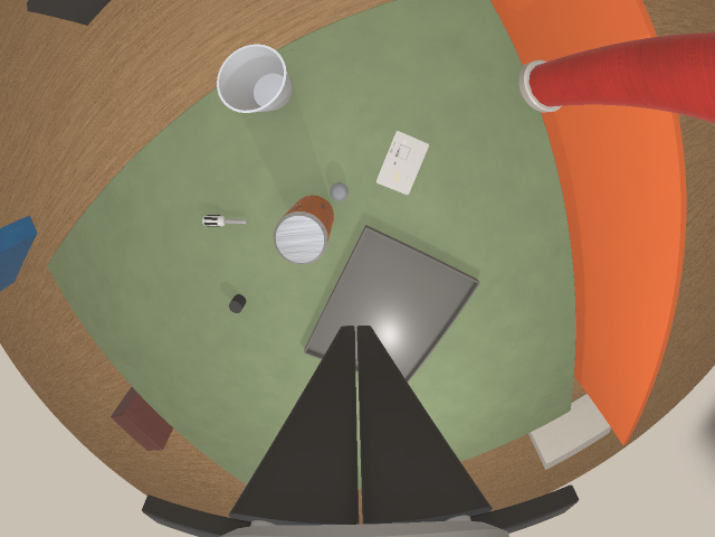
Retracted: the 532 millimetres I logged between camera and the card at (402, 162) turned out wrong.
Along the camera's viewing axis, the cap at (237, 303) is 481 millimetres out.
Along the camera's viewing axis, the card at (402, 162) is 417 millimetres out.
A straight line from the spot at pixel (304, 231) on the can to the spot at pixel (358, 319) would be 240 millimetres long.
